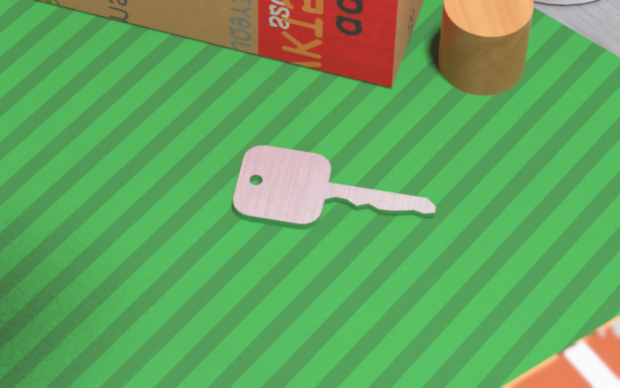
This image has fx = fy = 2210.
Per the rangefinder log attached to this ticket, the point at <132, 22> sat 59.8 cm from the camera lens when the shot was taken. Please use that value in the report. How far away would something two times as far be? 119.6 cm
